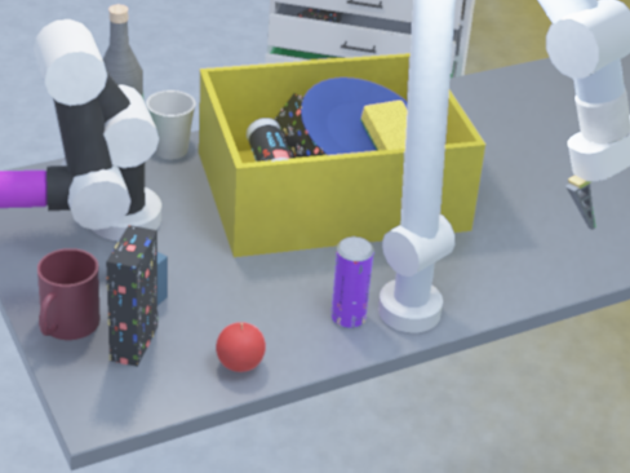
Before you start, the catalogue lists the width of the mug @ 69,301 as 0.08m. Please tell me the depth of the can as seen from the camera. It's 1.82m away.
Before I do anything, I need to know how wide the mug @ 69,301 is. No need to estimate: it's 0.08m.
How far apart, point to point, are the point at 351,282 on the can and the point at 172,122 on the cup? It comes to 0.49m.
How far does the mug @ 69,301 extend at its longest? 0.13m.
